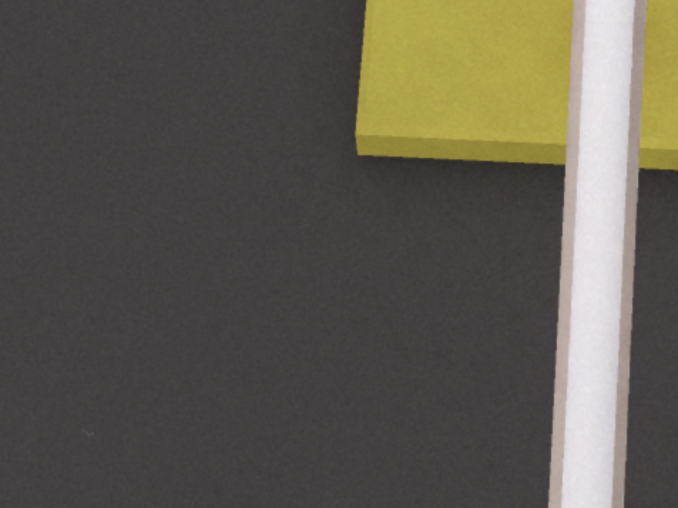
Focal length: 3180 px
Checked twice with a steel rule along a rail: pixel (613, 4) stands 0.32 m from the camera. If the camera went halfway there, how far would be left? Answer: 0.16 m.
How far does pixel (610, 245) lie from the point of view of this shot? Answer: 0.32 m.
